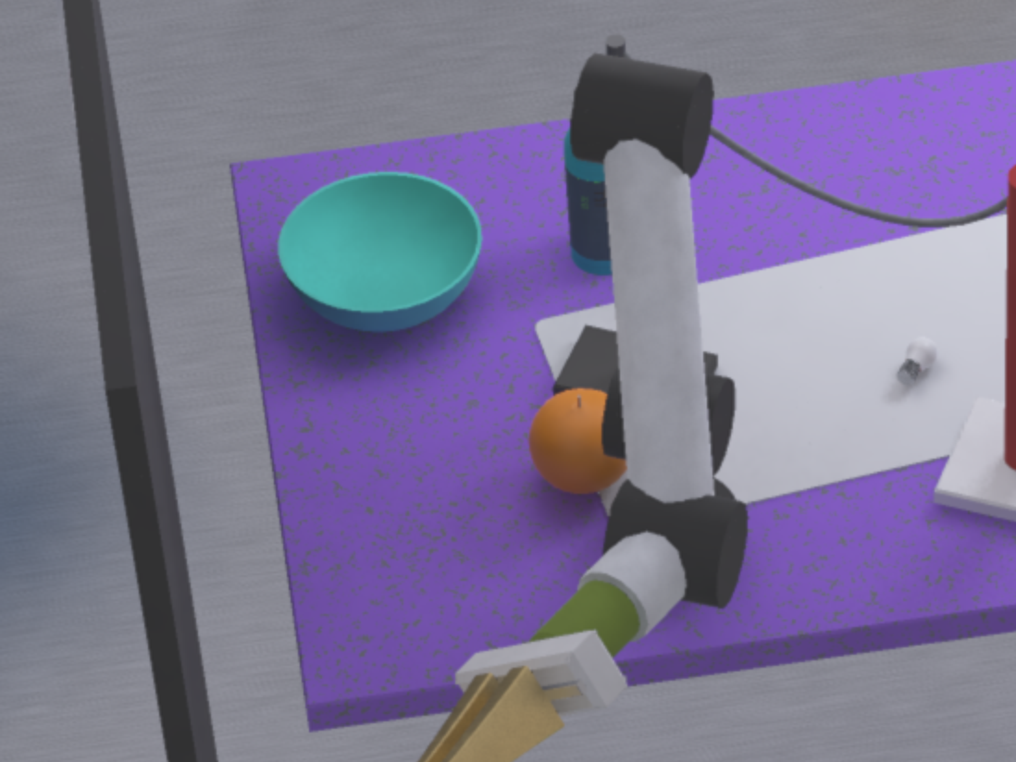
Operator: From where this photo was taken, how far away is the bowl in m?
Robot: About 3.75 m
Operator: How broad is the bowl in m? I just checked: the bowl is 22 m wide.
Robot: 22 m can't be right. It looks like about 0.15 m.
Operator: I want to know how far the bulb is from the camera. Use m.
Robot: About 3.63 m
